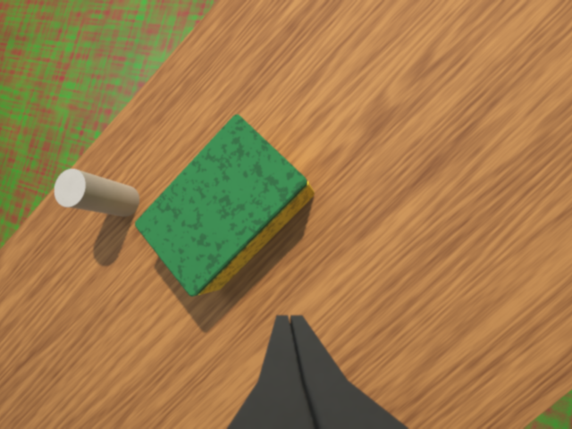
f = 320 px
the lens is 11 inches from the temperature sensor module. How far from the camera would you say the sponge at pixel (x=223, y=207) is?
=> Approx. 7.2 inches.
